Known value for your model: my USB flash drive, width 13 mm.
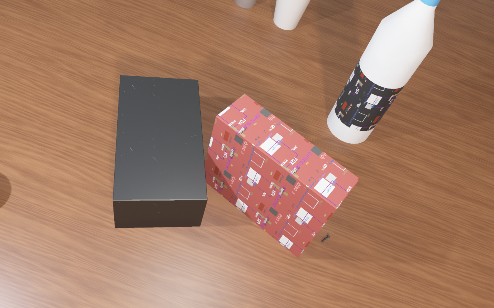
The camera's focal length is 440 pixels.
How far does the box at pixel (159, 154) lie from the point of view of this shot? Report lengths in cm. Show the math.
Physical span ≈ 12.6 cm
Edge pixels: (115, 151), (203, 151)
Span in pixels = 203 - 115 = 88 px
Depth = focal length × physical span / span in pixels = 440 × 12.6 / 88 = 63.0 cm
